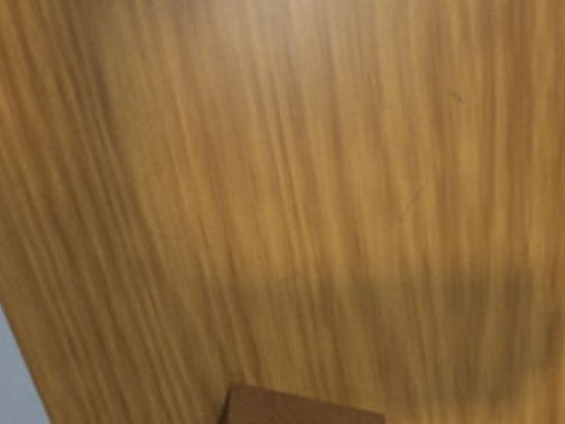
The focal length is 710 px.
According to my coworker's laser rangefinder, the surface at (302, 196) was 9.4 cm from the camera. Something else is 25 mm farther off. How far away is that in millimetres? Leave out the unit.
119
